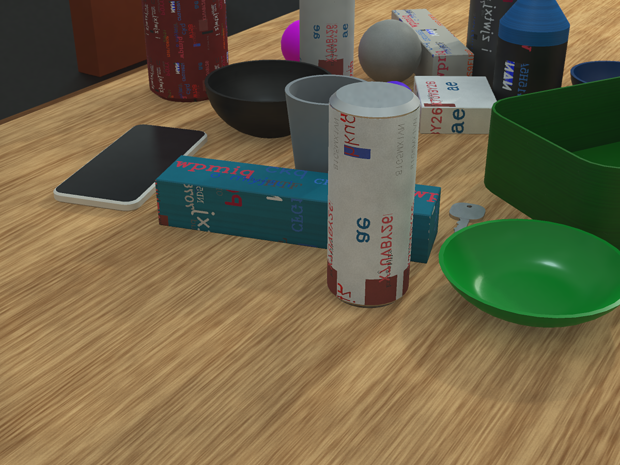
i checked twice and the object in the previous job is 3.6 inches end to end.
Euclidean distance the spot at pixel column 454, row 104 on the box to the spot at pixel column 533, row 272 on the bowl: 10.2 inches.
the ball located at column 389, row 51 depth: 34.6 inches.
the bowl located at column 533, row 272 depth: 22.8 inches.
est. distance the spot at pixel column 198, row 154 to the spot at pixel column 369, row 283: 11 inches.
